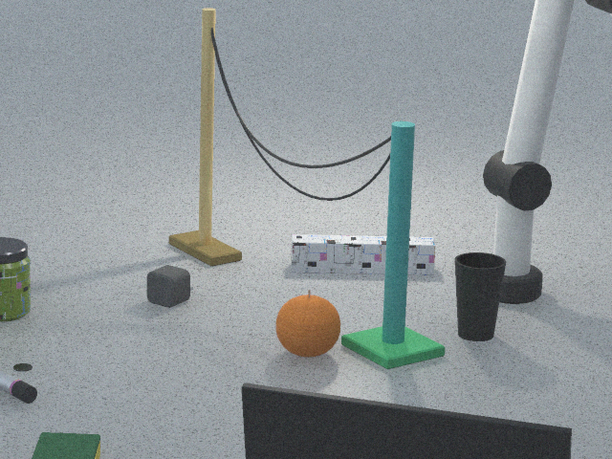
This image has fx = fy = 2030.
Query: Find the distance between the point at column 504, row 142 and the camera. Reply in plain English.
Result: Roughly 3.55 m from the viewpoint.
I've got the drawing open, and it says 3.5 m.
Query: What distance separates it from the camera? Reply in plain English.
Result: 3.5 m.
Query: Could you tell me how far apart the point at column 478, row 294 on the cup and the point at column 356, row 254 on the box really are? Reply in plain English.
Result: I get 0.3 m.
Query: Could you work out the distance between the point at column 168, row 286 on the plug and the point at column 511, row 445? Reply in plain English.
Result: I get 0.89 m.
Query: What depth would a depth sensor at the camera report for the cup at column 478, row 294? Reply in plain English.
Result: That's 2.56 m.
